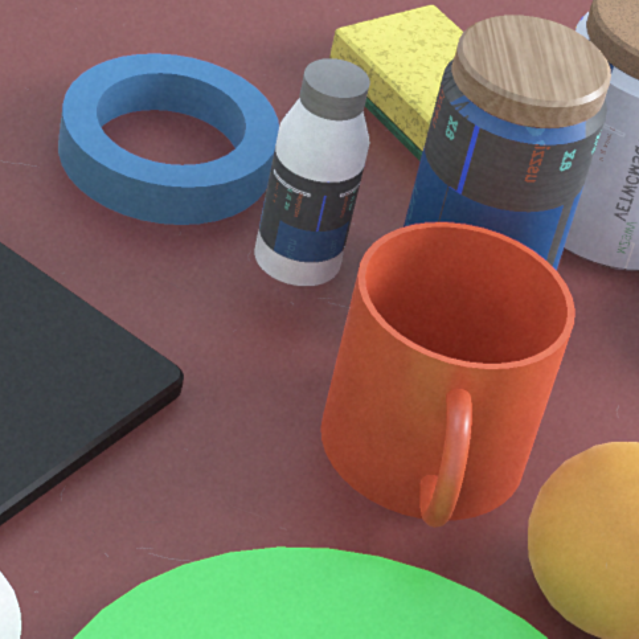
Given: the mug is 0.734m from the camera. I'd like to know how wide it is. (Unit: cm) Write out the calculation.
Depth ~ 73.4 cm (as stated)
Edge pixels: (342, 338), (545, 407)
Apparent size = sqrt((545 - 342)**2 + (407 - 338)**2) = 214 px
Focal length ~ 2140 px
True size = depth * apparent size / focal length = 73.4 * 214 / 2140 = 7.3 cm
